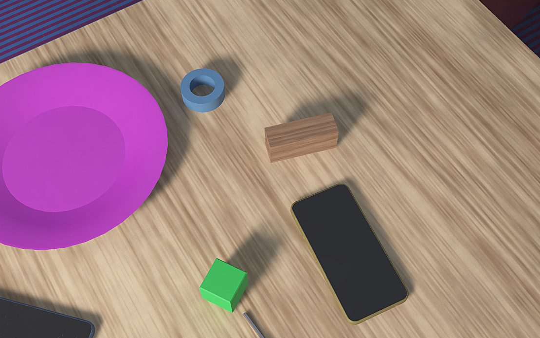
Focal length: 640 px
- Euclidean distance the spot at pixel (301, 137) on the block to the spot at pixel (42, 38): 117 centimeters.
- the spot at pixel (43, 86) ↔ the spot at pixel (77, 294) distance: 28 centimeters.
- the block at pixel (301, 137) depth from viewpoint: 74 centimeters.
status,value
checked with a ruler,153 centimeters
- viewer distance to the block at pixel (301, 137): 153 centimeters.
